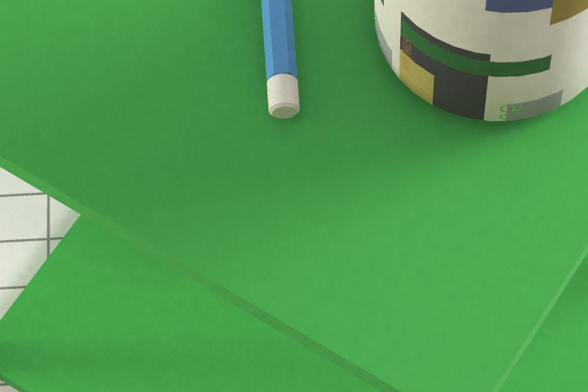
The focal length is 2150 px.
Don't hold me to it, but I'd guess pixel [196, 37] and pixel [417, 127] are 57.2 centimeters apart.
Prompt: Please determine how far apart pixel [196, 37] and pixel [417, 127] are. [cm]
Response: 8.1 centimeters

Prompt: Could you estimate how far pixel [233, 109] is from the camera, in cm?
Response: 70.8 centimeters

